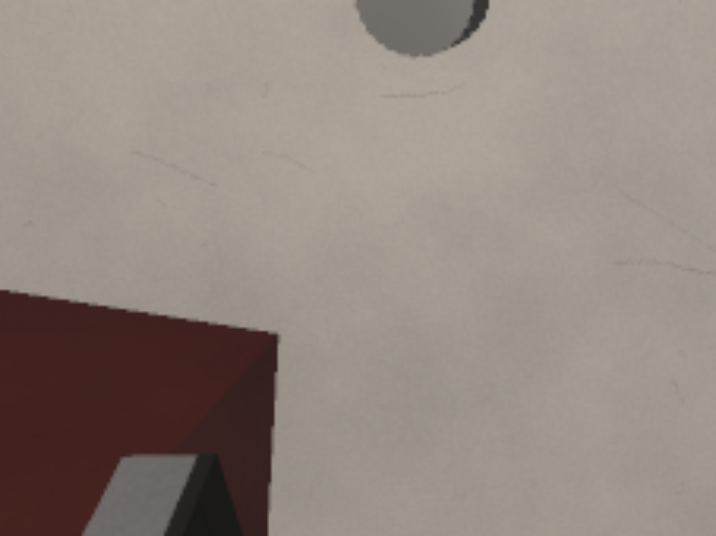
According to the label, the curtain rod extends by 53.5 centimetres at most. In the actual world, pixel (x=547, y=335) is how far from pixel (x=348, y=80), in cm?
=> ~5.6 centimetres
